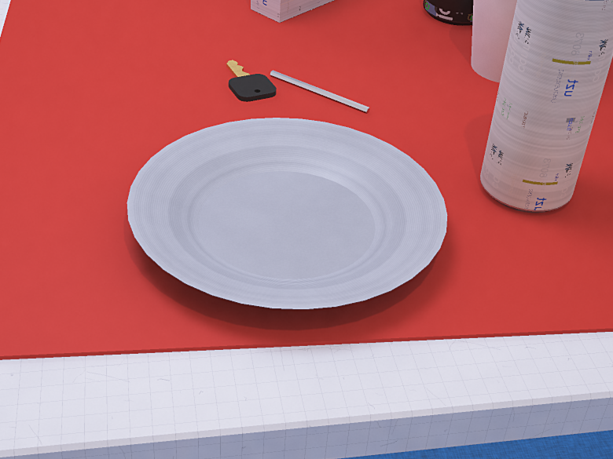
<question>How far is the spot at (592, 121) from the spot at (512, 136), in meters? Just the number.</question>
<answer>0.043</answer>
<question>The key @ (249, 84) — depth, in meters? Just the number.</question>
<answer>0.616</answer>
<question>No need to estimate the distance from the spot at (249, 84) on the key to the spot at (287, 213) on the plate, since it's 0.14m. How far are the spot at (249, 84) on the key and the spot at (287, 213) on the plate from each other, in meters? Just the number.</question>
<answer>0.14</answer>
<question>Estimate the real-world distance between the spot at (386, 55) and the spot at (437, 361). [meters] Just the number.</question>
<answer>0.292</answer>
